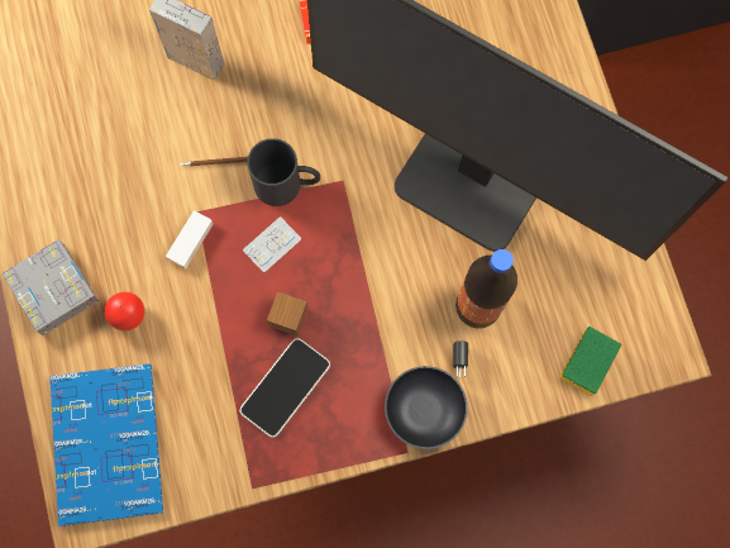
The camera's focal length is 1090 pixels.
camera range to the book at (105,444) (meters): 1.7
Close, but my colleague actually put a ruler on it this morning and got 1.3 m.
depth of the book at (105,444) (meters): 1.3
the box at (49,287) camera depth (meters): 1.3
